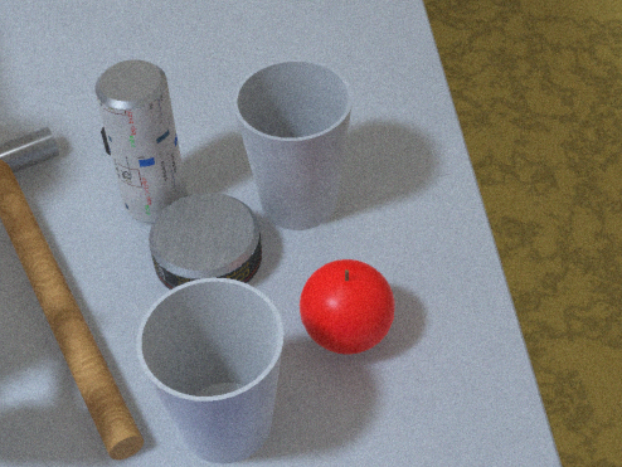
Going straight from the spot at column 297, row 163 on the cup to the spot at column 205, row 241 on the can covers 9.3 cm.
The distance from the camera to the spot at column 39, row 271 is 79.1 cm.
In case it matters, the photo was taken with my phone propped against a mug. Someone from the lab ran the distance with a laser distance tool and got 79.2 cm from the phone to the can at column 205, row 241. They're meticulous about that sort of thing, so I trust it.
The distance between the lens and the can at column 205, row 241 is 79.2 cm.
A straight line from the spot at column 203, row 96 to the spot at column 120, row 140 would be 18.3 cm long.
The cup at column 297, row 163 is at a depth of 76.7 cm.
